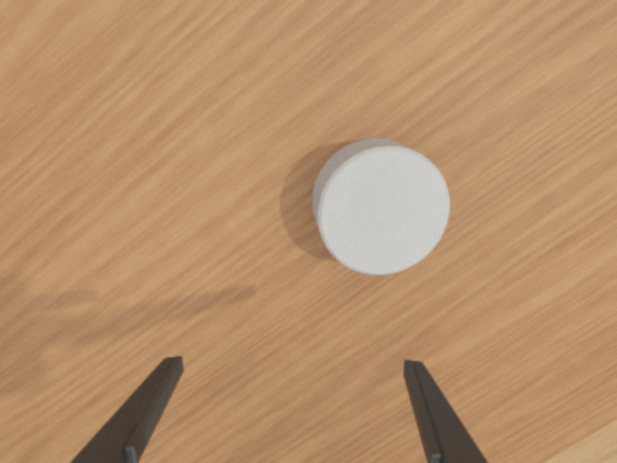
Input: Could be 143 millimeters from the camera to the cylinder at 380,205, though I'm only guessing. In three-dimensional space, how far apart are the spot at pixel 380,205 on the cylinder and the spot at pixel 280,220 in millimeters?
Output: 52
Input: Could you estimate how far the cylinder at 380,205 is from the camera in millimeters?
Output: 185
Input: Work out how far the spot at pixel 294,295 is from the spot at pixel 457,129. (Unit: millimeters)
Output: 115
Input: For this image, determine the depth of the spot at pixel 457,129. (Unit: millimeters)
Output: 204
